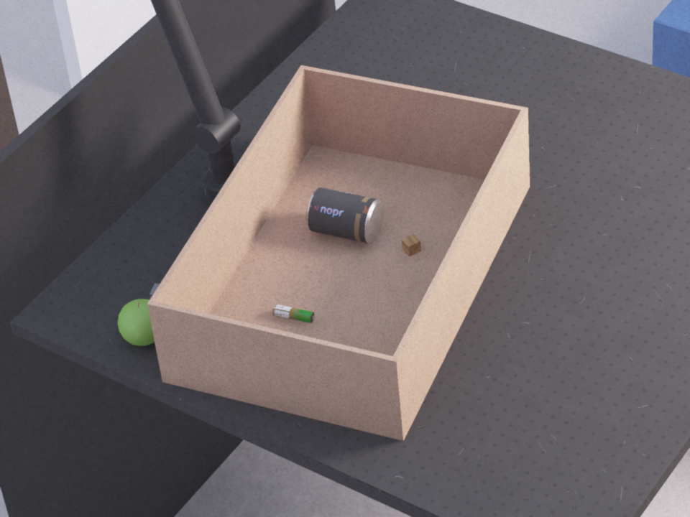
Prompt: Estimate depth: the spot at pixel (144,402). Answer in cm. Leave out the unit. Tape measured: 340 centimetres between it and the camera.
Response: 340

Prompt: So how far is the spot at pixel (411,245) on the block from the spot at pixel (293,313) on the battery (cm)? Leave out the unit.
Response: 19

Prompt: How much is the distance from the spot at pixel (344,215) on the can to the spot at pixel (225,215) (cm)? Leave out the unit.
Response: 17

